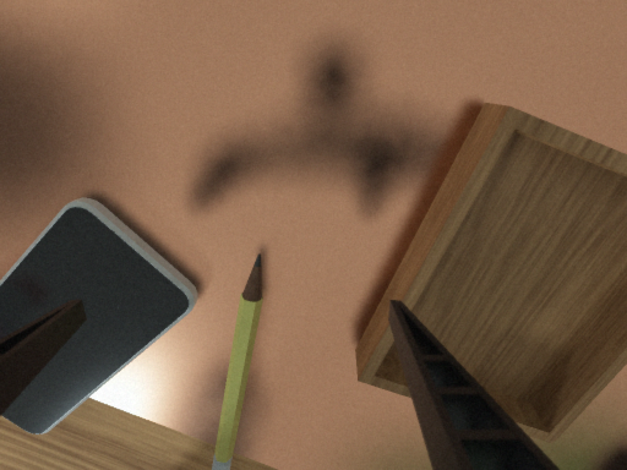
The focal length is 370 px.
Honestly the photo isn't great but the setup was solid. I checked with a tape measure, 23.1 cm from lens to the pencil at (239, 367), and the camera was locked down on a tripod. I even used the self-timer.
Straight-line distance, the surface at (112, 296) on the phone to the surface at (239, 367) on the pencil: 8.8 cm.
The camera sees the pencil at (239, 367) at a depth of 23.1 cm.
